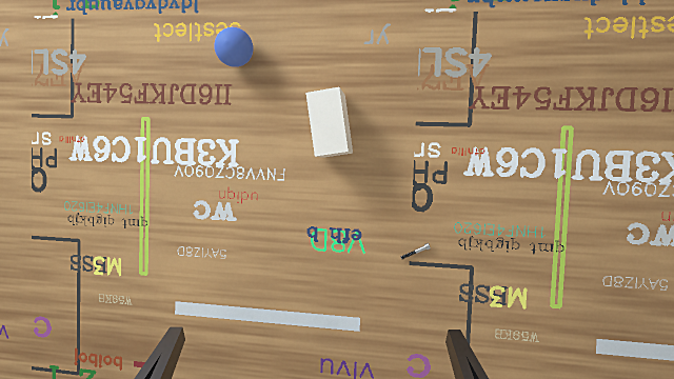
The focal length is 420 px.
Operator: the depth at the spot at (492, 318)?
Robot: 28.8 cm.
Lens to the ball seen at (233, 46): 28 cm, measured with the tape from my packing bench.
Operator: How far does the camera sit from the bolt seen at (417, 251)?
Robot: 28.9 cm.
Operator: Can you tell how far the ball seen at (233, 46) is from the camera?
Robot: 28 cm.
